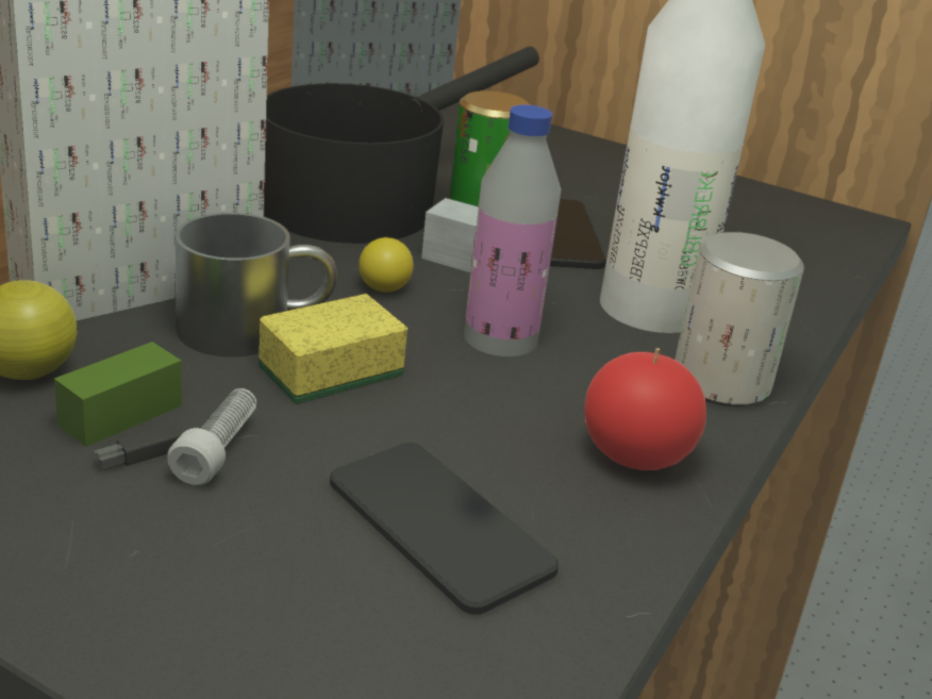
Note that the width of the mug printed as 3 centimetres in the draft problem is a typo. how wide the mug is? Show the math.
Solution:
Distance ≈ 83.5 cm
Endpoints: (176, 285), (335, 285)
Size in the image = 335 − 176 = 159 px
Focal length ≈ 1140 px
Physical size = distance × size in the image / focal length = 83.5 × 159 / 1140 = 11.6 cm
